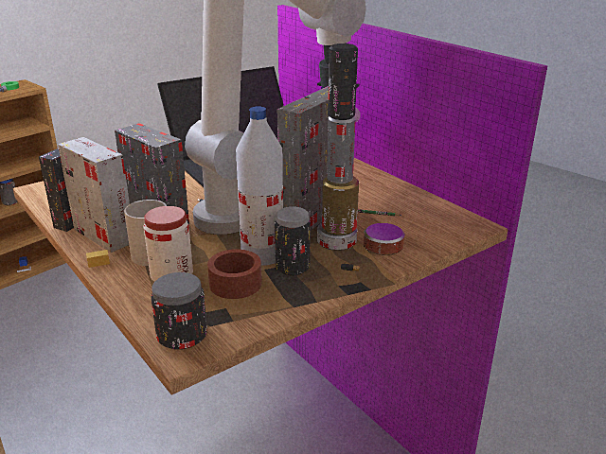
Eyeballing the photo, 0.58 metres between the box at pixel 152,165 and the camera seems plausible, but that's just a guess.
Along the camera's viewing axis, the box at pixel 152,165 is 1.311 metres out.
